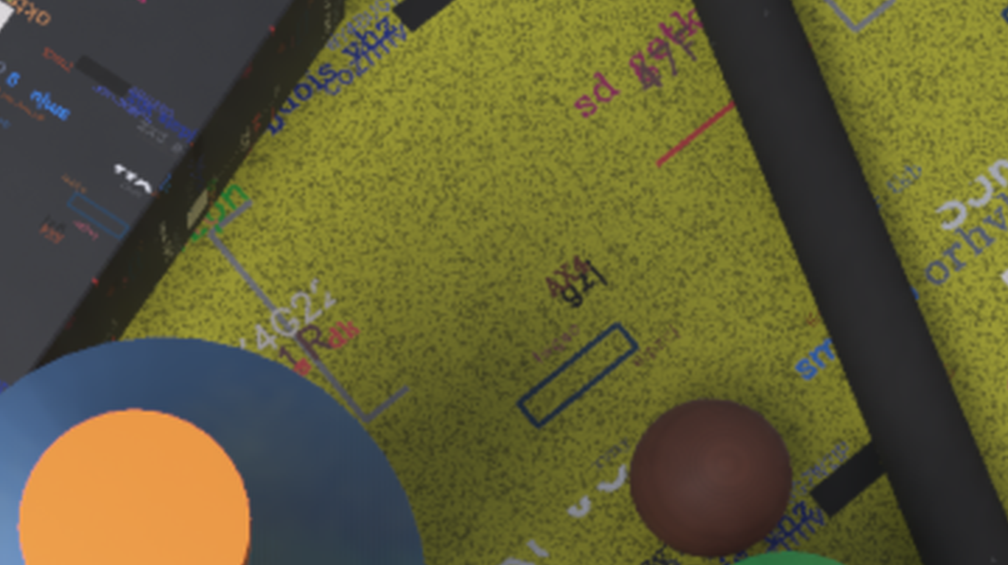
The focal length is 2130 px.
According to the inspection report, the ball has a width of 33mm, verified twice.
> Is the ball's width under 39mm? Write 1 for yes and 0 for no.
1
